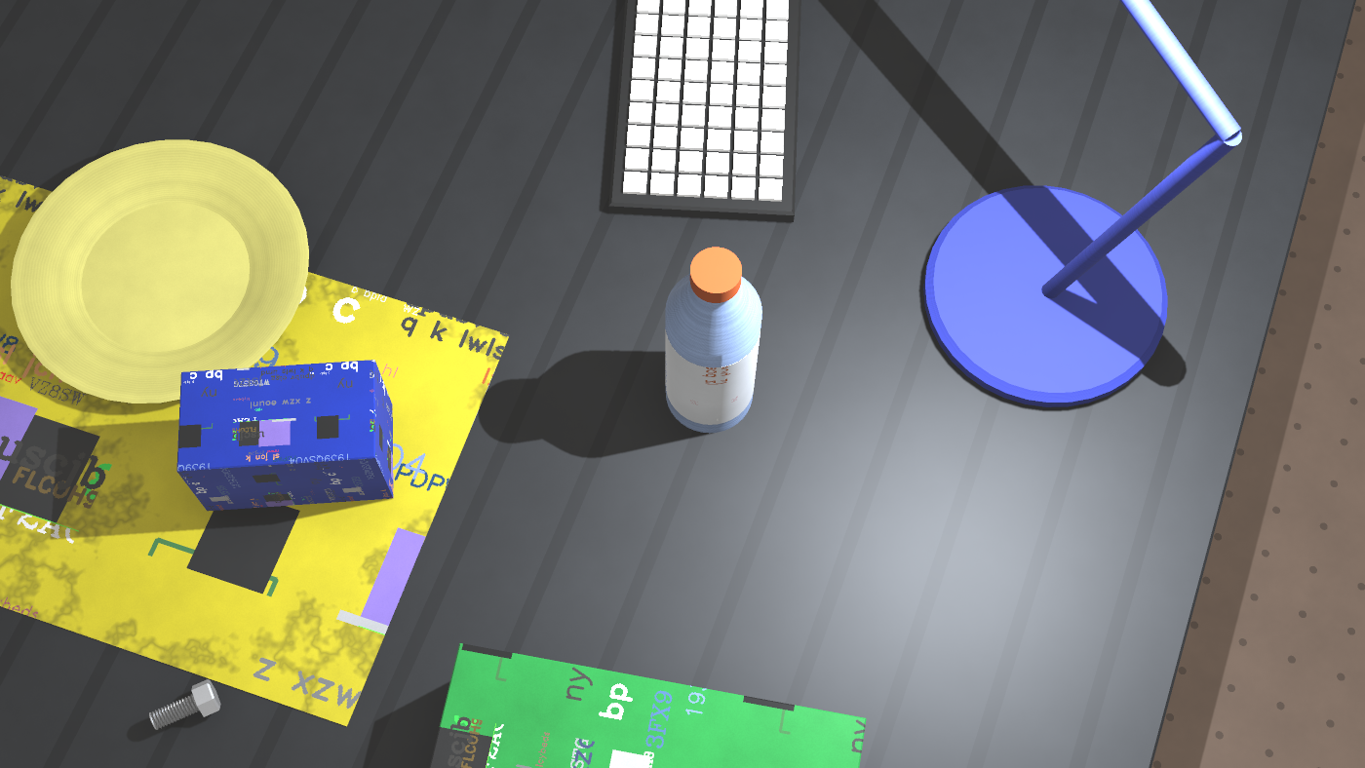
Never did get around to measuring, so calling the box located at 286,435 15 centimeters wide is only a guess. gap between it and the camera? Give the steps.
Actual size ≈ 13.1 cm
Opposite edges: (179, 442), (392, 428)
Size in pixels = √((392 - 179)² + (442 - 428)²) = 213 px
Focal length ≈ 1710 px
Depth = focal length · actual size / size in pixels = 1710 · 13.1 / 213 = 105.2 cm
